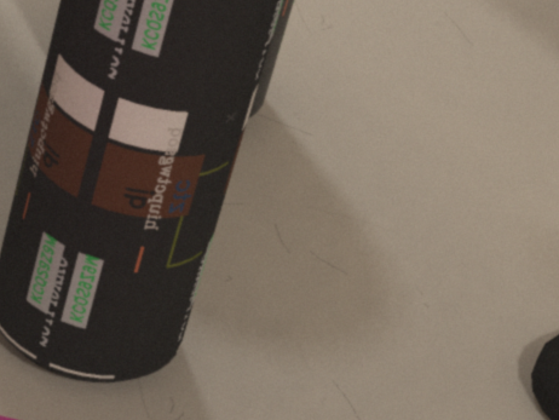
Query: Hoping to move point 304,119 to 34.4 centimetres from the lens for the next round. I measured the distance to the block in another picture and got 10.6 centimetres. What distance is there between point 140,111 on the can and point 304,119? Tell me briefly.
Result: I get 19.3 centimetres.
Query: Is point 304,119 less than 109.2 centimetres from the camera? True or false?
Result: true
